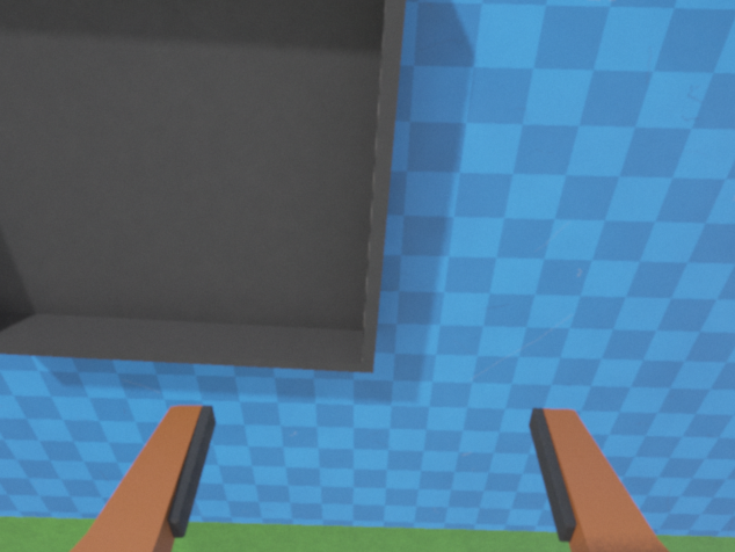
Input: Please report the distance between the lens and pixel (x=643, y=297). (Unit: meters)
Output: roughly 0.288 m
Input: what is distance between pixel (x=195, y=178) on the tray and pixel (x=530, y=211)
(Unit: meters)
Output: roughly 0.143 m
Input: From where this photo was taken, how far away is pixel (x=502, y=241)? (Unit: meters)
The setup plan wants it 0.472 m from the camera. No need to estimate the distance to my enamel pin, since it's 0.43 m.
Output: roughly 0.268 m
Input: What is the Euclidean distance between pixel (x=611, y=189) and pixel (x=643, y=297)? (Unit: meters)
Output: roughly 0.068 m
